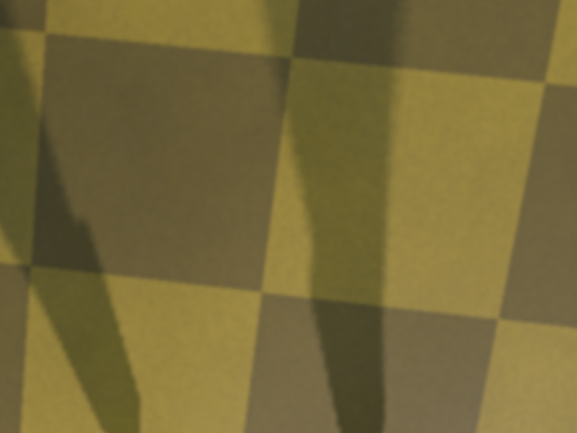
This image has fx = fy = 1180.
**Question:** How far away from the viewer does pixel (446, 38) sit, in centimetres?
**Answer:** Depth: 13.1 centimetres.

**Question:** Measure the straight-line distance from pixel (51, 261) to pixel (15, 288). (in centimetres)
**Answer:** Close to 0.6 centimetres.

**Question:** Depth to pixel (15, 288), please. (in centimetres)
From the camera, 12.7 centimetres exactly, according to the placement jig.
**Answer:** 12.7 centimetres from the camera.

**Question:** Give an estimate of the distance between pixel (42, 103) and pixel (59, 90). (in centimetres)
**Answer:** 0.2 centimetres

